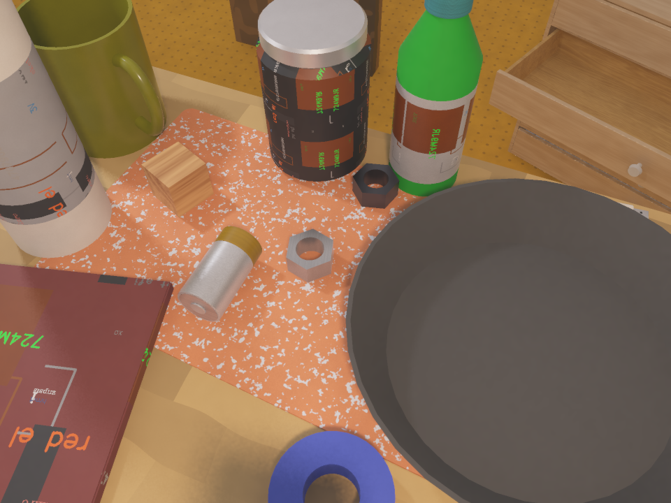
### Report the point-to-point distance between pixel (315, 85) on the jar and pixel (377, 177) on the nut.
~105 millimetres

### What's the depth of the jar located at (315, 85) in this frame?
~400 millimetres

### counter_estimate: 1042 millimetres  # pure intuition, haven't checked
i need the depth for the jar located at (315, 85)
~400 millimetres

